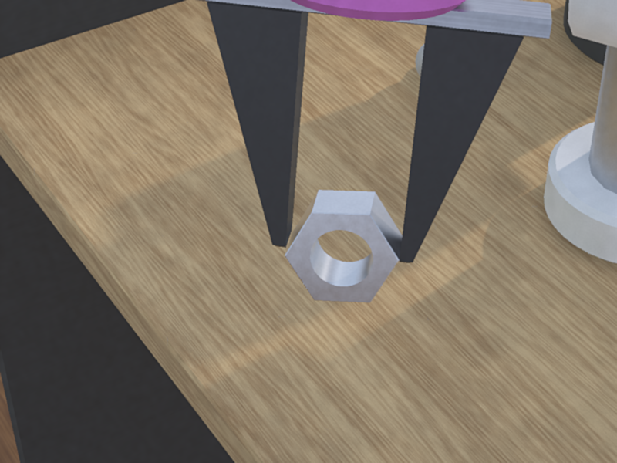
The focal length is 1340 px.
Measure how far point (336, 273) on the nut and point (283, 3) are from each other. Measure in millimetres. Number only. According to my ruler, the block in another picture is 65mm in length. 95
